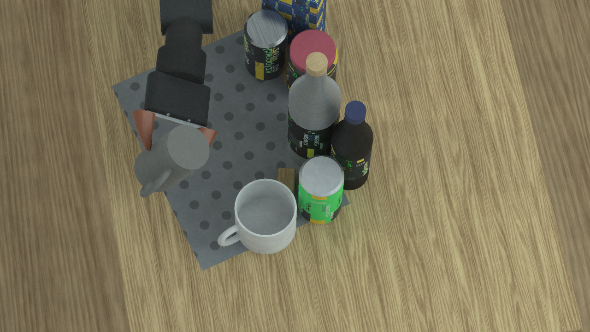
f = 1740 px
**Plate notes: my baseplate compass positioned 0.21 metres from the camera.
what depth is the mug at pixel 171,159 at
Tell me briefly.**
2.48 metres or so.

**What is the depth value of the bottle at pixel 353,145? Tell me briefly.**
Roughly 2.51 metres.

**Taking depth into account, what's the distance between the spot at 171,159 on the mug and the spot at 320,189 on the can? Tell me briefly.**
approx 0.22 metres

